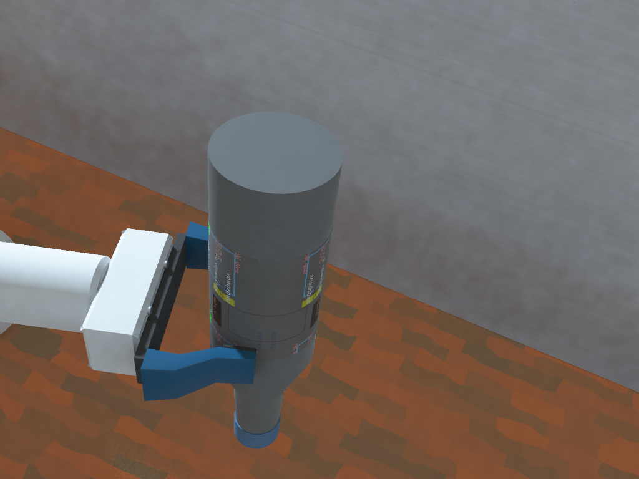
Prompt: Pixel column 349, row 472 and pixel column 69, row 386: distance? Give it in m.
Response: About 0.269 m

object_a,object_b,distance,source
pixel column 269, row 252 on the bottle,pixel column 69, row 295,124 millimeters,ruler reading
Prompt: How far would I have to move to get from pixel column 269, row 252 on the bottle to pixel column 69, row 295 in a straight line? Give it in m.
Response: 0.124 m

